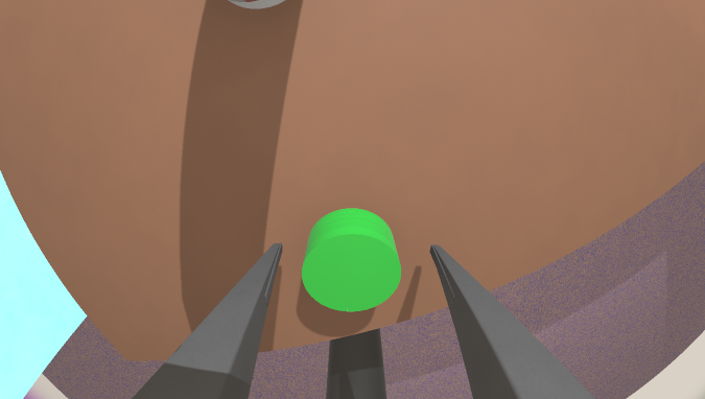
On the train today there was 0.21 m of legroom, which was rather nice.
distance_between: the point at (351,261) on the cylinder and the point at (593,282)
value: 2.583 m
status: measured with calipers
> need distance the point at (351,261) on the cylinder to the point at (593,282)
2.583 m
